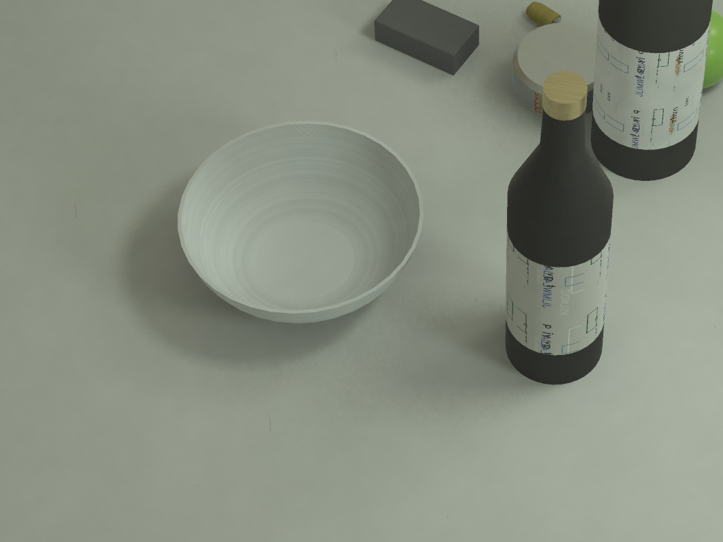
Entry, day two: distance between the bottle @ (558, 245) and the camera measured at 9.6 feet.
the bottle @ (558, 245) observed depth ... 9.6 feet
